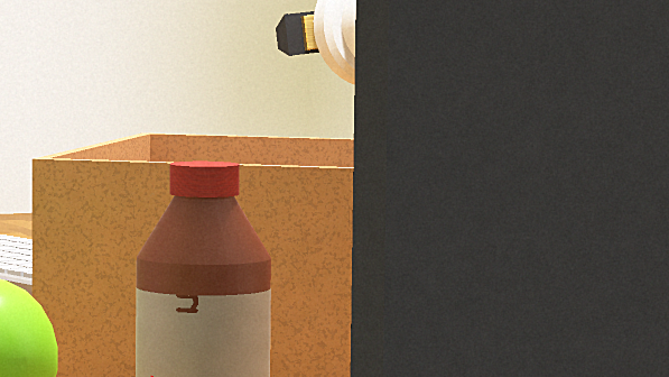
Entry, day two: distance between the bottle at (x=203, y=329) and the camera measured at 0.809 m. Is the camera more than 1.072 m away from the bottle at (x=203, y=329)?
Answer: No
